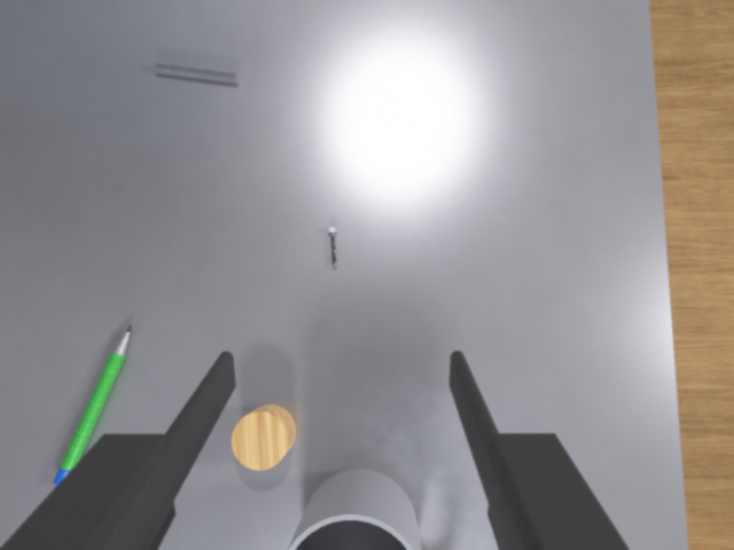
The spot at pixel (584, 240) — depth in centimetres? 36.8
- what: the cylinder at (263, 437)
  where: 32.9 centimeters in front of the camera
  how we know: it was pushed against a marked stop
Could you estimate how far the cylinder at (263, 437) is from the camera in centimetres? 32.9
